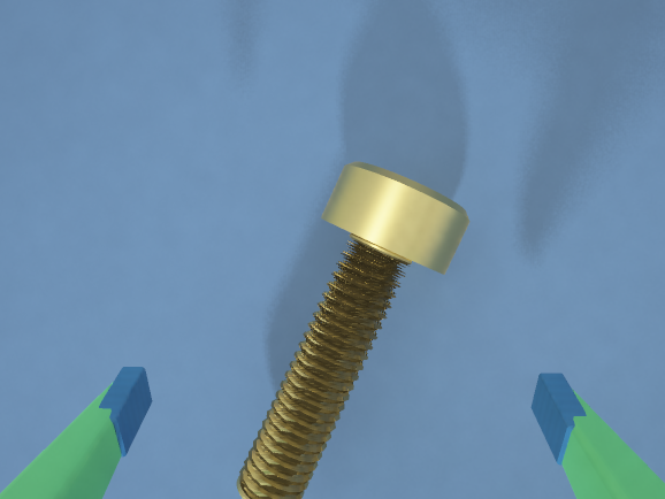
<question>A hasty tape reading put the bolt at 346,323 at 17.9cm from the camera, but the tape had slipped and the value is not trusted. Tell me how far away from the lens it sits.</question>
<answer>13.3cm</answer>
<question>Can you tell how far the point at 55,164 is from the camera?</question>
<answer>22.2cm</answer>
